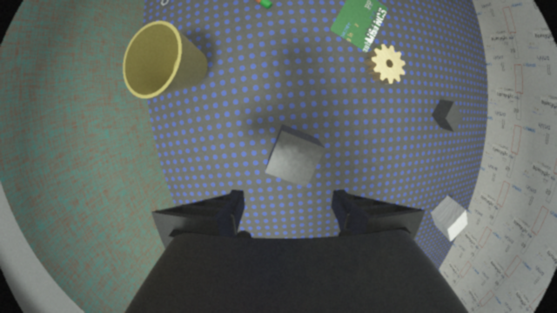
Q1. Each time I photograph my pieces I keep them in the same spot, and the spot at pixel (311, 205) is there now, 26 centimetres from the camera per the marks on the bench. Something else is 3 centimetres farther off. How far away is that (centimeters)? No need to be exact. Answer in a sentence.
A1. Going by the figure you gave, it's 29 centimetres.

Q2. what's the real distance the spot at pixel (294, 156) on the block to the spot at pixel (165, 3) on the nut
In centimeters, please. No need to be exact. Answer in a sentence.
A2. The vector from the spot at pixel (294, 156) on the block to the spot at pixel (165, 3) on the nut has a length of 28 centimetres.

